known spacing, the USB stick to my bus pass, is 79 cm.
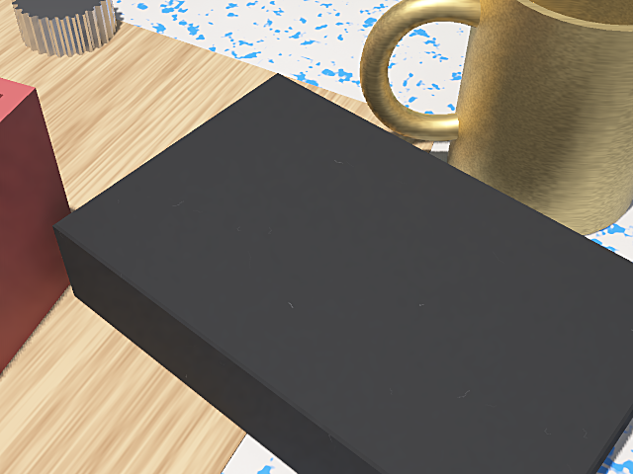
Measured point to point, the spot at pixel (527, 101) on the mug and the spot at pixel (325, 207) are 7.2 cm apart.
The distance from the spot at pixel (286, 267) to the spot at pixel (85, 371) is 7.2 cm.
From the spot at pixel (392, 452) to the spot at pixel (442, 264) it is 6.3 cm.
